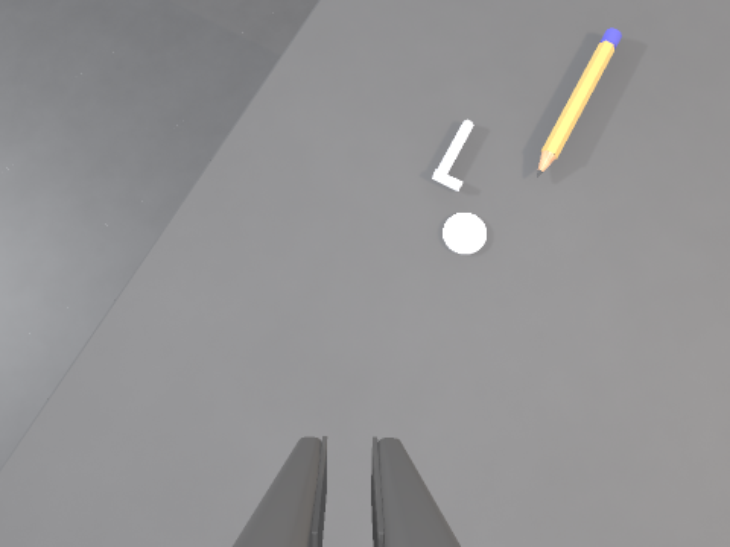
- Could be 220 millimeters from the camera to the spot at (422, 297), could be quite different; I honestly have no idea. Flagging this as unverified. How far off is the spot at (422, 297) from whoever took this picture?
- 321 millimeters
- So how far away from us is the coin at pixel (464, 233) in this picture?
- 327 millimeters
